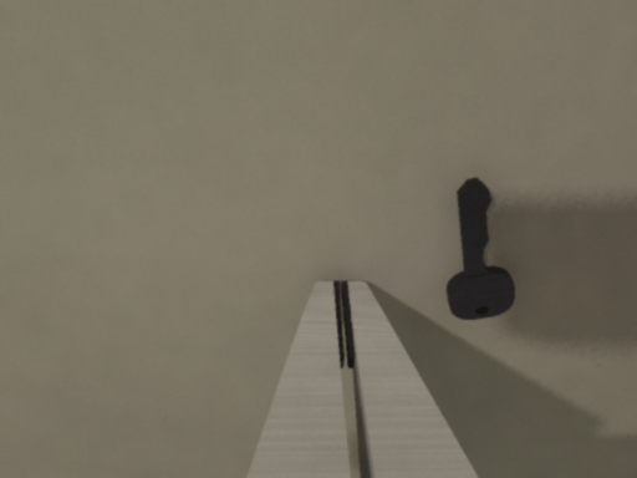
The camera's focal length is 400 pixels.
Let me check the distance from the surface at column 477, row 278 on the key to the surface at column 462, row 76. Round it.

6 cm

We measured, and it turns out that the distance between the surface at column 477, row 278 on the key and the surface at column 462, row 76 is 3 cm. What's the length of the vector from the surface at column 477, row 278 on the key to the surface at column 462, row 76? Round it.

3 cm

